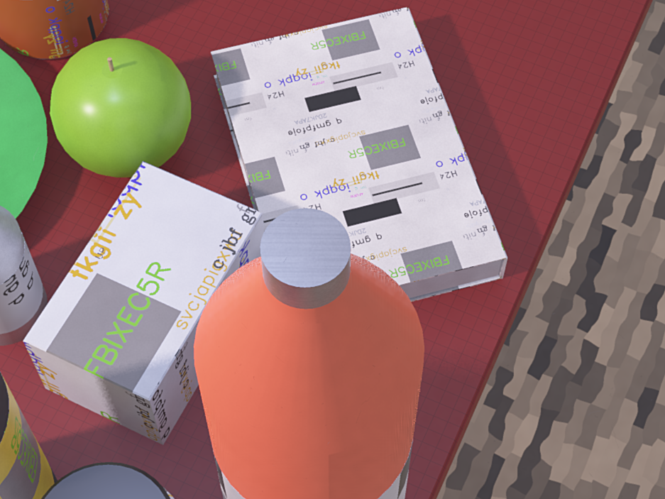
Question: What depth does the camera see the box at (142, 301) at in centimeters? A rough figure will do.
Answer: 72

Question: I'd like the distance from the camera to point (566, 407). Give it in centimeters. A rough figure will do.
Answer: 173

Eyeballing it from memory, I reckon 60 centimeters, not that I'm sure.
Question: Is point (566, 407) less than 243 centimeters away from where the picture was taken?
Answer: yes

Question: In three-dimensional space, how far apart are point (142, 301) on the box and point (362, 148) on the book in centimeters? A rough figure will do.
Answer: 17

